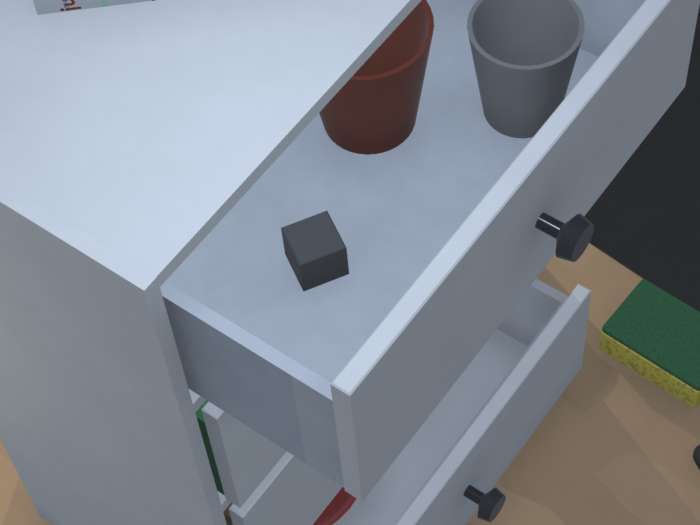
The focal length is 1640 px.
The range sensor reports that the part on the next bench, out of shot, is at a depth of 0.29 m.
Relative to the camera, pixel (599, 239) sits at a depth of 2.54 m.
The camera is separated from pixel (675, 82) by 1.02 m.
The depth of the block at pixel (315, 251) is 0.96 m.
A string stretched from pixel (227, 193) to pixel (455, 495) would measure 0.47 m.
